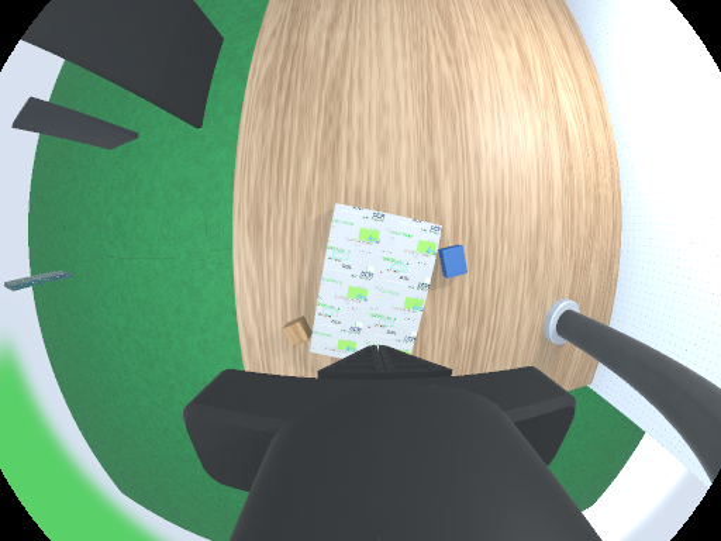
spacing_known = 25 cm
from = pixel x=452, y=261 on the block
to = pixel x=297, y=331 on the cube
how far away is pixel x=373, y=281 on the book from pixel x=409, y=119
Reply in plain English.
The 3D distance between pixel x=373, y=281 on the book and pixel x=409, y=119 comes to 25.7 cm.
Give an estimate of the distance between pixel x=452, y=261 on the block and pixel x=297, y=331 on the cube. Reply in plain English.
In the real scene, pixel x=452, y=261 on the block and pixel x=297, y=331 on the cube are separated by 25 cm, point to point.
